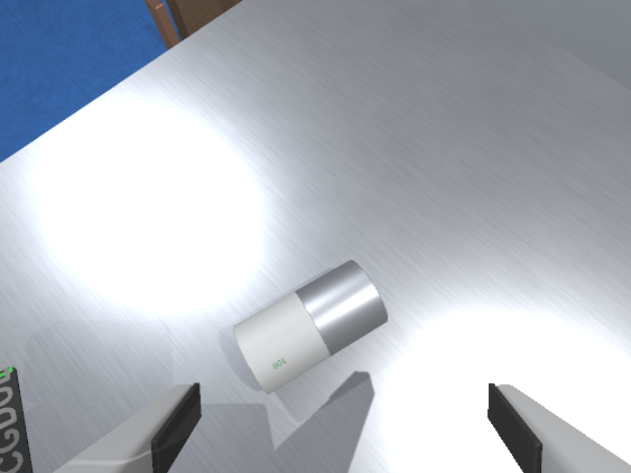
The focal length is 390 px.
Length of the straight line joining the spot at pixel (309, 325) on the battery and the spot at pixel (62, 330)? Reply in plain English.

Close to 12.8 centimetres.

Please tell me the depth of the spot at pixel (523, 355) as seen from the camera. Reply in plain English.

18.4 centimetres, roughly.

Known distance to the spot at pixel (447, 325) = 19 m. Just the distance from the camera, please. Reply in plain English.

About 19 centimetres, going by the photo. Is 19 m a typo?

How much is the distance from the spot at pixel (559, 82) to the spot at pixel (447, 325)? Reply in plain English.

Roughly 17.6 centimetres.

